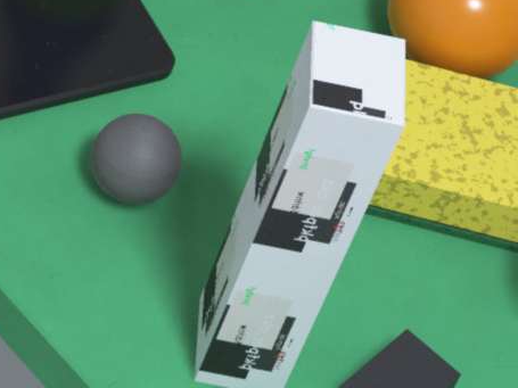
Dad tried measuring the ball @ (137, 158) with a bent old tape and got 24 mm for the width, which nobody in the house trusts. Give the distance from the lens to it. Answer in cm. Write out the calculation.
Actual size ≈ 3.9 cm
Endpoints: (91, 159), (181, 159)
Size in the image = 181 - 91 = 90 px
Focal length ≈ 2890 px
Distance from the camera = focal length · actual size / size in the image = 2890 · 3.9 / 90 = 125.2 cm
